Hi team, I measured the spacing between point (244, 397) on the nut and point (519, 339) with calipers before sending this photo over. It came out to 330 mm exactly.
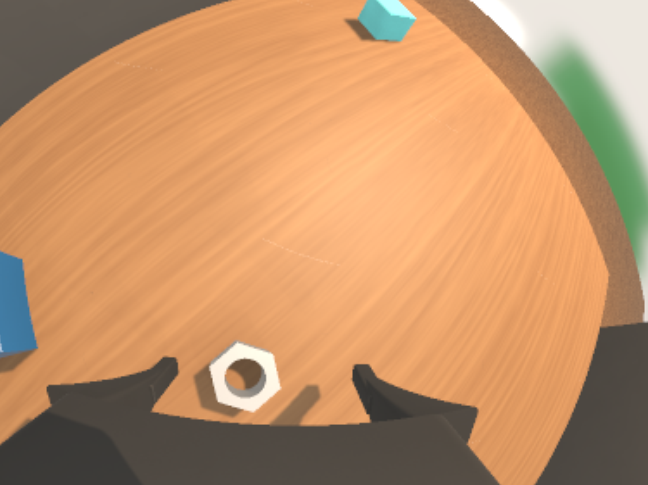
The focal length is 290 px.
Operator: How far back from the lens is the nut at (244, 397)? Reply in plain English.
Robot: The nut at (244, 397) has a depth from the camera of 170 mm.
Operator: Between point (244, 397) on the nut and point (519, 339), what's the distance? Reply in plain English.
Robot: Going straight from point (244, 397) on the nut to point (519, 339) covers 330 mm.
